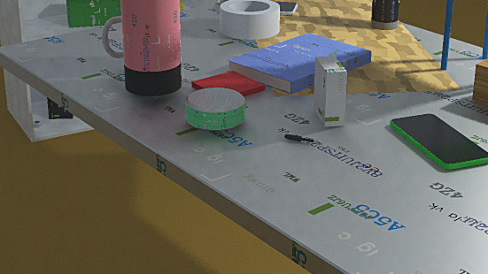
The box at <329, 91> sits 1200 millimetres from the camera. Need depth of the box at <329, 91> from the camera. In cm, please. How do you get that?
Depth = 120.0 cm (from the question)
Answer: 120.0 cm
